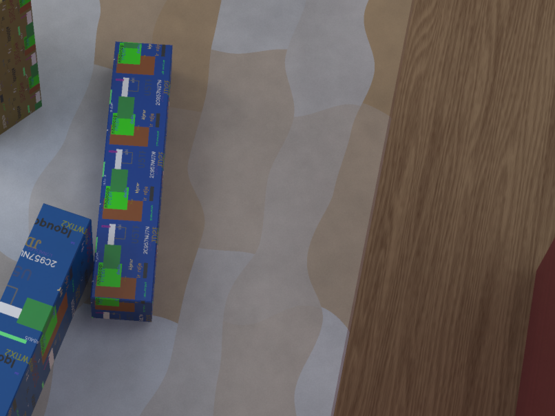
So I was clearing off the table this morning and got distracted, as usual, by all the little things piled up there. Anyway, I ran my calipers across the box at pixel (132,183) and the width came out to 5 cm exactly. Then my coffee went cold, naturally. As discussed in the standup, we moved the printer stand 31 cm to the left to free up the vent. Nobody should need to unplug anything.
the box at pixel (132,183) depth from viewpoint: 133 cm.
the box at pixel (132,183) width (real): 5 cm.
